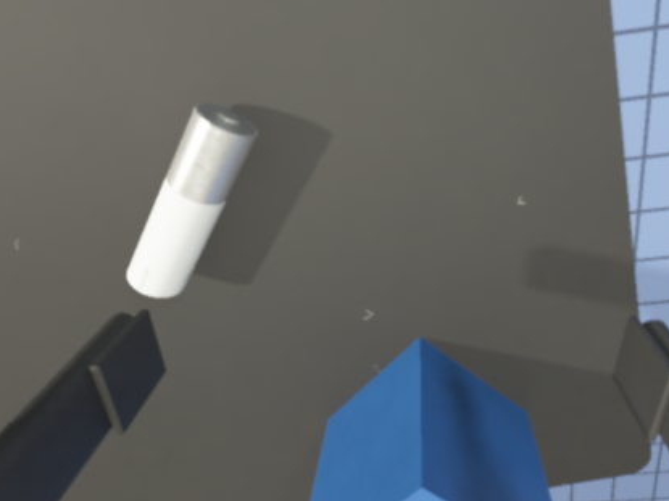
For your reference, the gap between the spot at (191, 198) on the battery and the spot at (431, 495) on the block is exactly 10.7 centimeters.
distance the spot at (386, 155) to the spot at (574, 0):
6.9 centimeters
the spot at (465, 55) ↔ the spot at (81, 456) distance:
12.5 centimeters
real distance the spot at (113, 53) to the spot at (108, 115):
1.9 centimeters
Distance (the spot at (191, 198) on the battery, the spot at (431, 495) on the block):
10.7 centimeters
